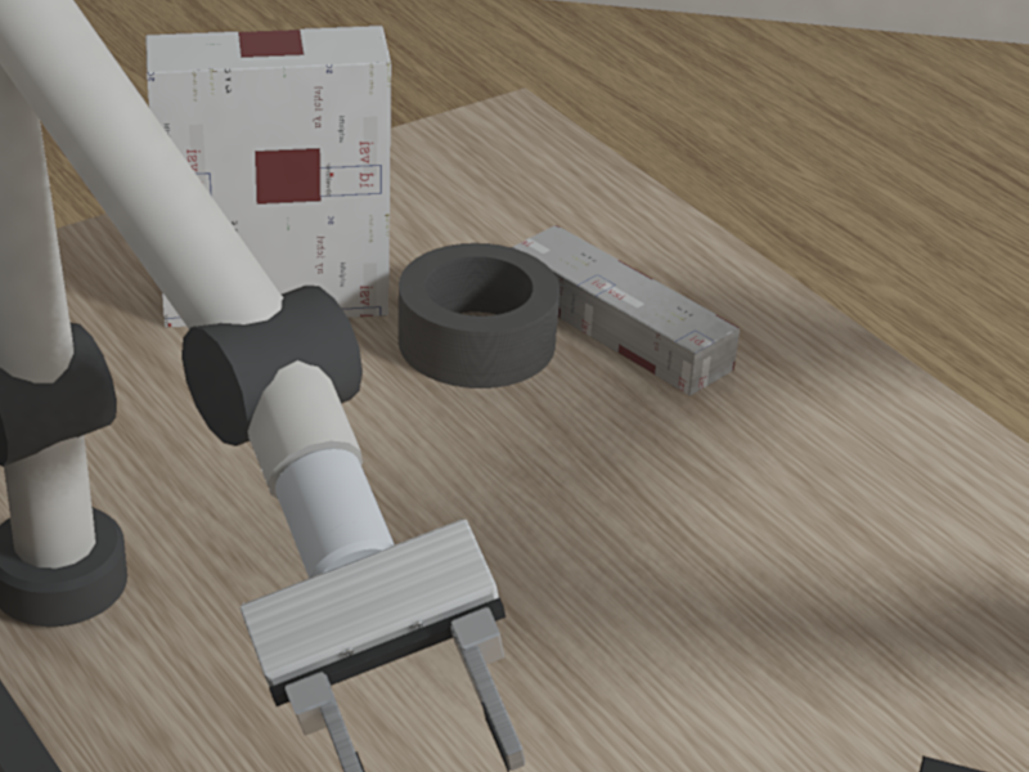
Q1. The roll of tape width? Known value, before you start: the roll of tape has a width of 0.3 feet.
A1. 0.3 feet wide.

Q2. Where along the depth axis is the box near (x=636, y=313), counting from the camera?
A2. The depth is 3.9 feet.

